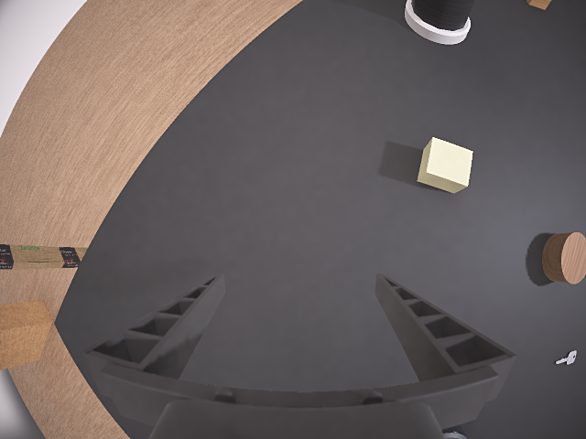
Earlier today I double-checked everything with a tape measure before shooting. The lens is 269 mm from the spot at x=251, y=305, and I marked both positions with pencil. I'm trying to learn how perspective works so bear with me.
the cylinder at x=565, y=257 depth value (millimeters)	170
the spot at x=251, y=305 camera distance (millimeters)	269
